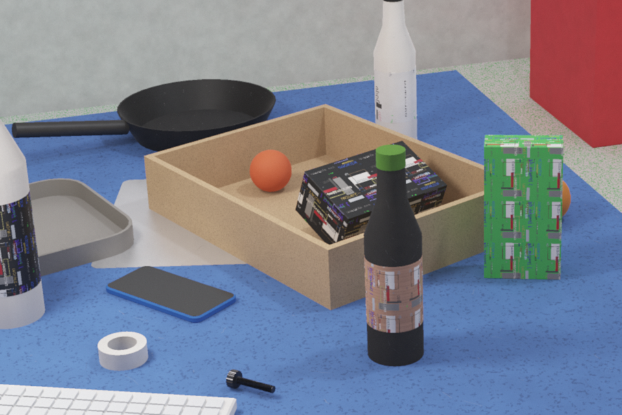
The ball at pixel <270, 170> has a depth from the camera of 196cm.
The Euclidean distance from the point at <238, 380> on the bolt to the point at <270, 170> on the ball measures 51cm.
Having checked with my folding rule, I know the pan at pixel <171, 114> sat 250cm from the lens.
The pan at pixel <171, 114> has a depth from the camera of 250cm.
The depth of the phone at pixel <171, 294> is 185cm.
